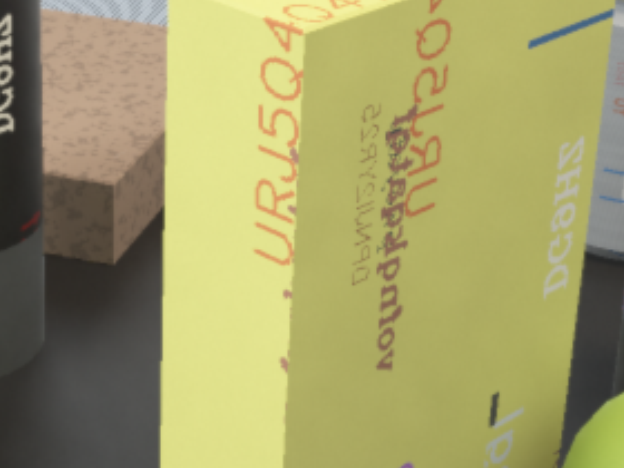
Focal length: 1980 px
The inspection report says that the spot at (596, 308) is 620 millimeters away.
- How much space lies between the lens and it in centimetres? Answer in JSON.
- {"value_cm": 62}
